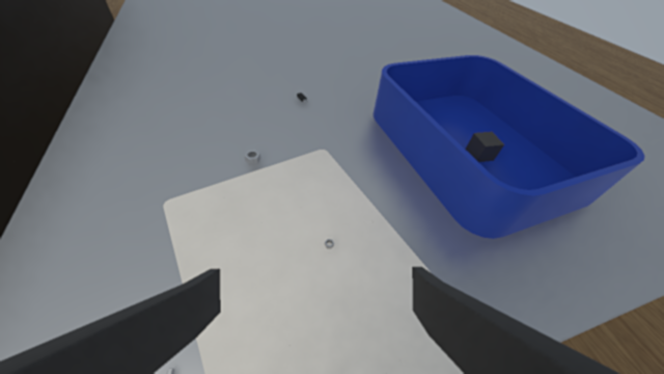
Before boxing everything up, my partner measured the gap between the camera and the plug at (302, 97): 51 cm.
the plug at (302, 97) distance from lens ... 51 cm
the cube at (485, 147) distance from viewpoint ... 40 cm
